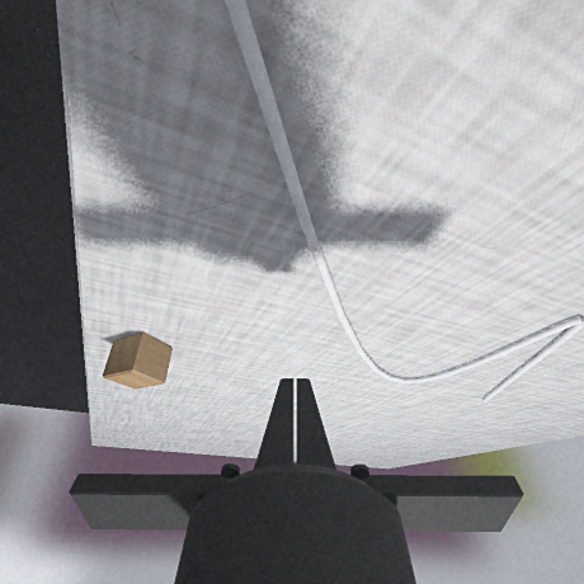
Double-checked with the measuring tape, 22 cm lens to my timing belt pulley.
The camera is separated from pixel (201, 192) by 13 cm.
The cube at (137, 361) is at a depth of 21.8 cm.
